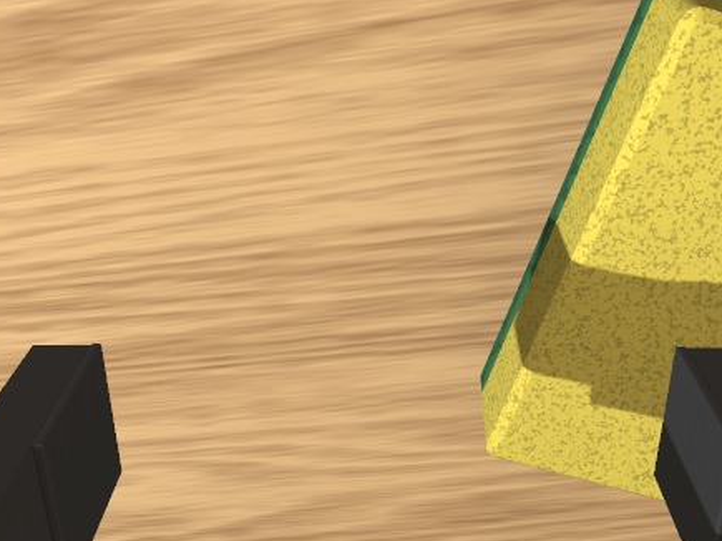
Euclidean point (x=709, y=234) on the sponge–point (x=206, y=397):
13 centimeters
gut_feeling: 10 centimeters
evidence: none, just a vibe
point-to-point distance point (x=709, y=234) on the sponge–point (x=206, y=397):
13 centimeters
